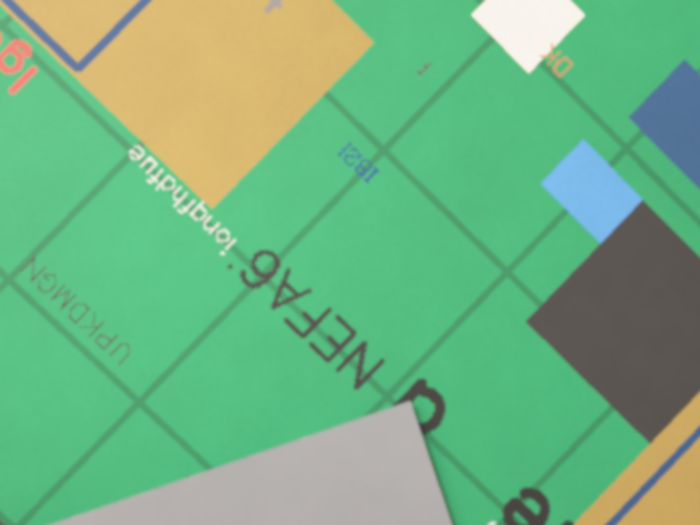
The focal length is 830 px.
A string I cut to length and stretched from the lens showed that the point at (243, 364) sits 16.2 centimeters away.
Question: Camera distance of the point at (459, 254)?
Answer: about 16.4 centimeters

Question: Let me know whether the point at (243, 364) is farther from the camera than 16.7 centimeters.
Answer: no

